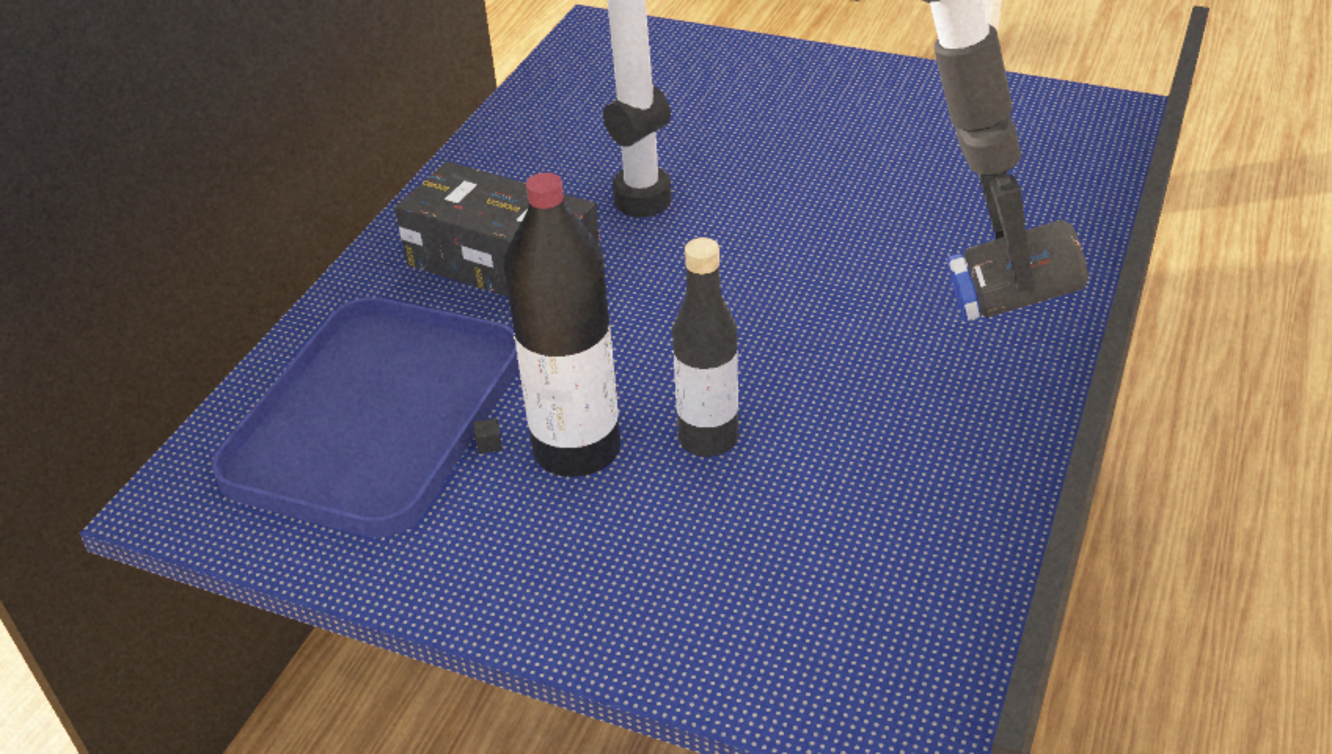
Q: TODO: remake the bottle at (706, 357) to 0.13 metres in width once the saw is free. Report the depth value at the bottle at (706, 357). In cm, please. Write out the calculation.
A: Actual size ≈ 5.6 cm
Endpoints: (674, 349), (736, 346)
Size in pixels = √((736 − 674)² + (349 − 346)²) = 62 px
Focal length ≈ 1390 px
Distance = focal length × actual size ÷ size in pixels = 1390 × 5.6 ÷ 62 = 125.5 cm
